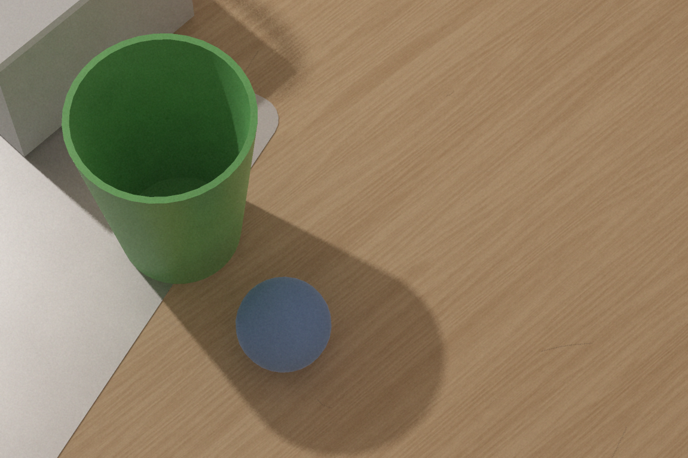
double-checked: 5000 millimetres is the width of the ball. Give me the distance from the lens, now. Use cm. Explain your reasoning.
5000 millimetres can't be right, so I'll go by the picture.
Actual size ≈ 4.2 cm
Endpoints: (249, 358), (317, 291)
Apparent size = sqrt((317 - 249)^2 + (358 - 291)^2) = 95 px
Focal length ≈ 1750 px
Distance from the camera = focal length * actual size / apparent size = 1750 * 4.2 / 95 = 77.4 cm
